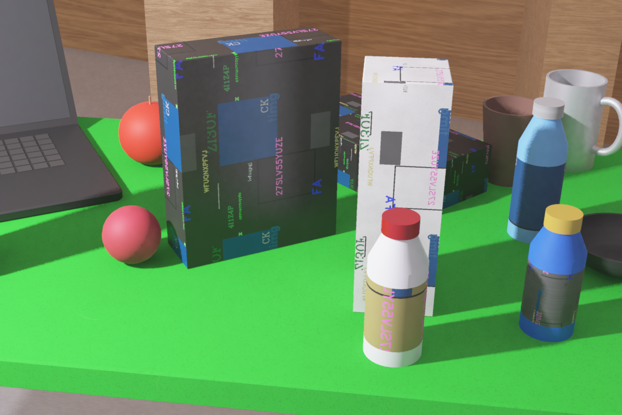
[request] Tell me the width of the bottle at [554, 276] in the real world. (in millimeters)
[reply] Looks like 46mm.
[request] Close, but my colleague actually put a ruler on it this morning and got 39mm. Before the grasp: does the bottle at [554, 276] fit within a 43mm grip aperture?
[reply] Yes.
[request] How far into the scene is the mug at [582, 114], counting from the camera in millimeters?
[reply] 876mm from the camera.
